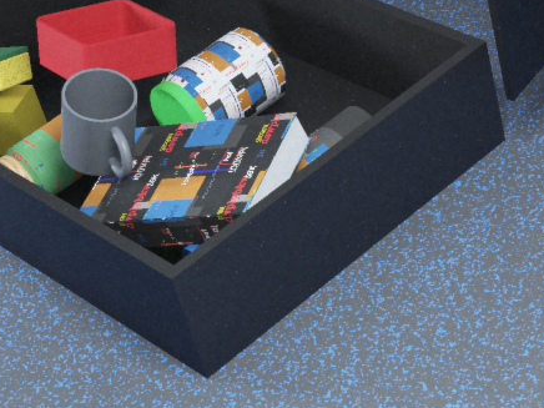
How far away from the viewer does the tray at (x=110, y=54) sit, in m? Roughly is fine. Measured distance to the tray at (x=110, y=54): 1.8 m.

1.8 m

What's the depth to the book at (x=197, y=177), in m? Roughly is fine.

1.7 m

